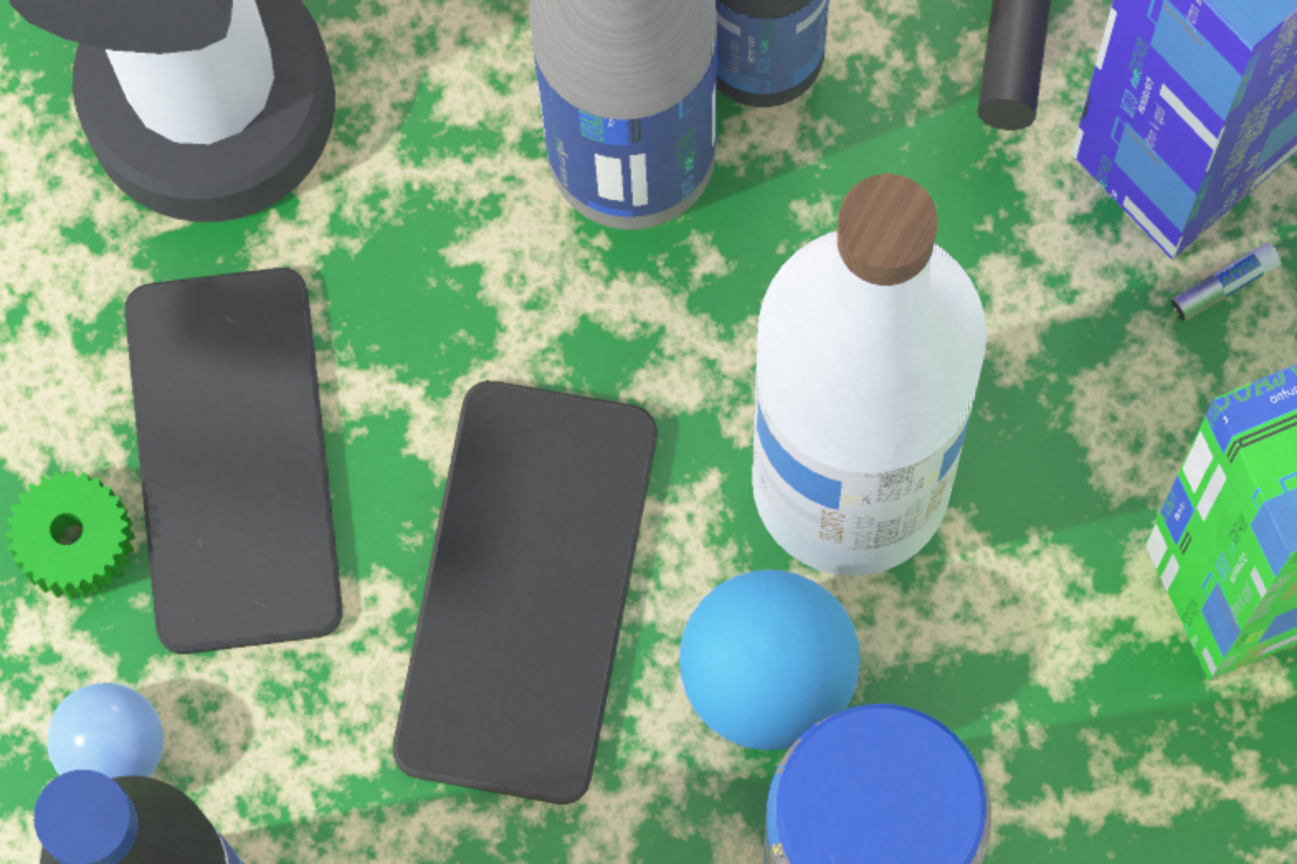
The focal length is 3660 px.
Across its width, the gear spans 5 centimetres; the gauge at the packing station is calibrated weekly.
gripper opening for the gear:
5 centimetres
